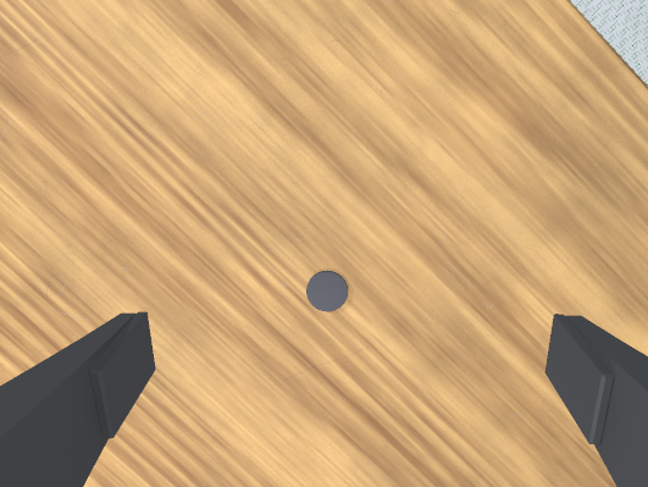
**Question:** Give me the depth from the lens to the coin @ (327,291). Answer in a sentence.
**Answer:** The z-distance from the camera to the coin @ (327,291) is 24.7 cm.

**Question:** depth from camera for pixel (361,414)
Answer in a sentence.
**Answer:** Pixel (361,414) has a depth from the camera of 26.3 cm.

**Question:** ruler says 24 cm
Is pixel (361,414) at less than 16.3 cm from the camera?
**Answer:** No.

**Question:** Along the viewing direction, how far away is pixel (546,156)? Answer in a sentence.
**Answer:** Measured from the camera, pixel (546,156) is 20.8 cm away.

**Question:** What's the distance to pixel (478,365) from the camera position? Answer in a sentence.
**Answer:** The distance from the camera to pixel (478,365) is 23.1 cm.

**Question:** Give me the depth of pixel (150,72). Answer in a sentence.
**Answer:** The camera is separated from pixel (150,72) by 21.2 cm.

